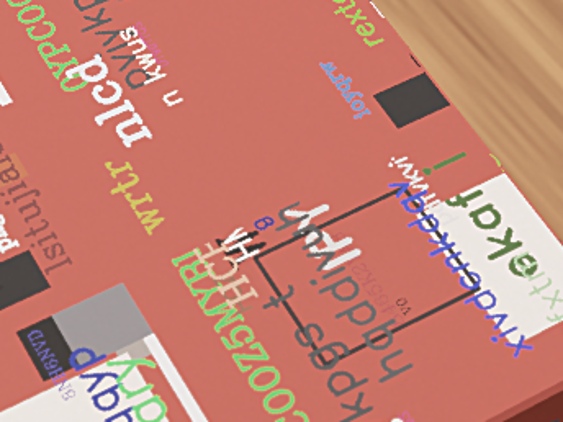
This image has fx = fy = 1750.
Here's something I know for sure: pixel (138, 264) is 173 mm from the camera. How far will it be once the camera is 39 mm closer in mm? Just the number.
134
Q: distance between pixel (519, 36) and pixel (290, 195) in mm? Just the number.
93
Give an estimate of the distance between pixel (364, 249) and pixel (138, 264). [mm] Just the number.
23
